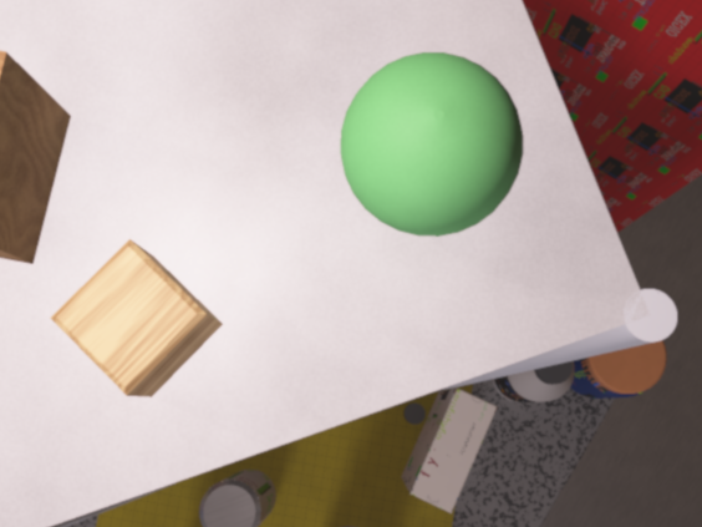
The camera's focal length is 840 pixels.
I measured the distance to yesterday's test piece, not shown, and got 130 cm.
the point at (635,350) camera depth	75.2 cm
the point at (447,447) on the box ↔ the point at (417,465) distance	5.4 cm
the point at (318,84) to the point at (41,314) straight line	9.4 cm
